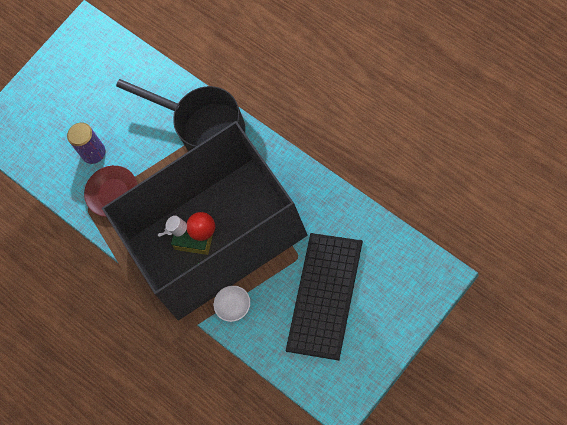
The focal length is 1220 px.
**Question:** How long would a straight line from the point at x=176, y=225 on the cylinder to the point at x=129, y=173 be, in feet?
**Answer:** ~0.9 feet

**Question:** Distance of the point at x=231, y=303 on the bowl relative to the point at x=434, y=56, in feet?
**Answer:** ~4.4 feet

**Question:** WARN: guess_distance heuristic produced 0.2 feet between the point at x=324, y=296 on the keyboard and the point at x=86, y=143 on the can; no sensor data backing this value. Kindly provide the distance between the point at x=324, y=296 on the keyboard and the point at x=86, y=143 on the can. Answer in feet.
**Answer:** ~2.3 feet

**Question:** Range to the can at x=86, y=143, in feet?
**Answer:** ~10 feet

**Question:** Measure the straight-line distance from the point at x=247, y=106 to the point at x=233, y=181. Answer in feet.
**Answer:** ~3 feet

